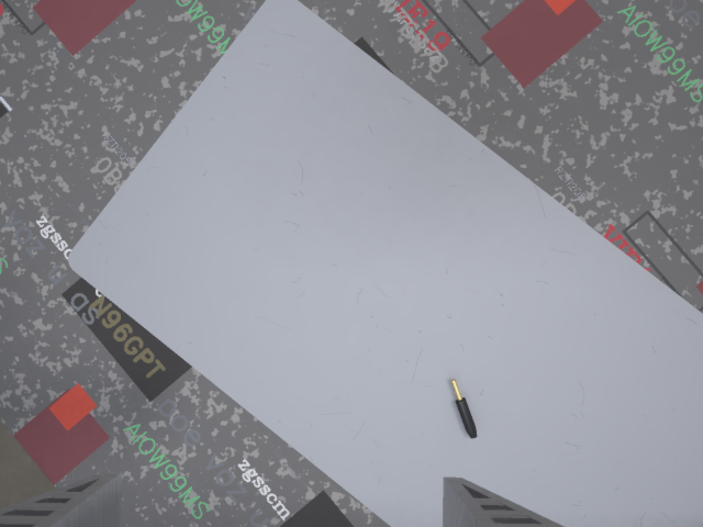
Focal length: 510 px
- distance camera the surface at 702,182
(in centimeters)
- about 44.7 centimeters
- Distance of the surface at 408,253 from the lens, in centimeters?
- about 44.1 centimeters
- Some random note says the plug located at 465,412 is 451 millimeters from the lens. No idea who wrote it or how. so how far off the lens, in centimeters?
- about 43.3 centimeters
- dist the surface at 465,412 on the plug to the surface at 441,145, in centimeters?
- about 22.5 centimeters
